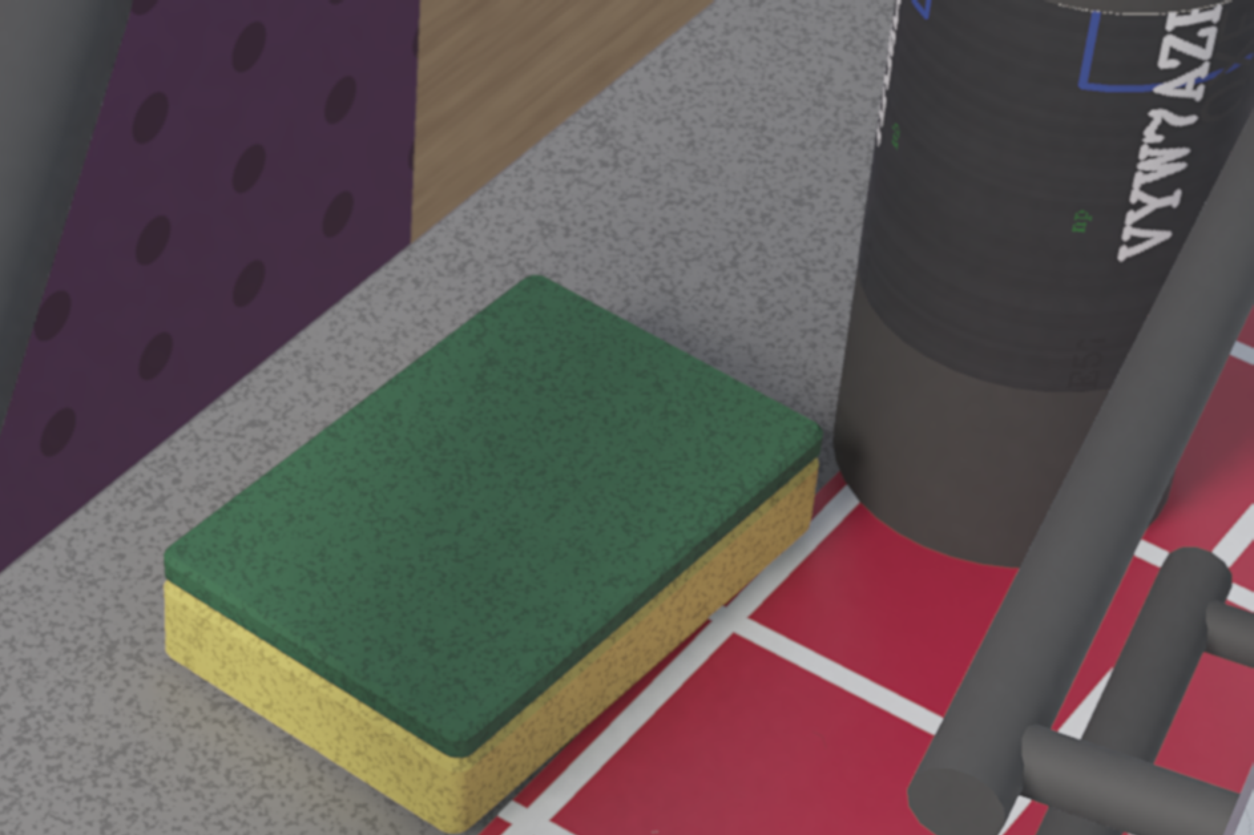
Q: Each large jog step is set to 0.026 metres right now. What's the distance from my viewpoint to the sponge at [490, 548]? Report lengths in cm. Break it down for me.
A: Real span ~ 6.8 cm
Endpoints: (367, 396), (624, 689)
Apparent span = sqrt((624 - 367)**2 + (689 - 396)**2) = 390 px
Focal length ~ 3660 px
Depth = focal length * real span / apparent span = 3660 * 6.8 / 390 = 63.8 cm
